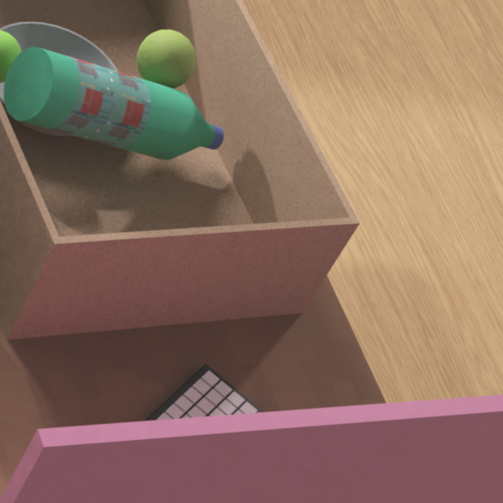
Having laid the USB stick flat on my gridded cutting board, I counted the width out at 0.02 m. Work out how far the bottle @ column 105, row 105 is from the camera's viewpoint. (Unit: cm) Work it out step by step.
Physical size ≈ 8.6 cm
Edges: (104, 143), (124, 73)
Size in the image = √((124 − 104)² + (143 − 73)²) = 73 px
Focal length ≈ 2240 px
Depth = focal length × physical size / size in the image = 2240 × 8.6 / 73 = 263.9 cm
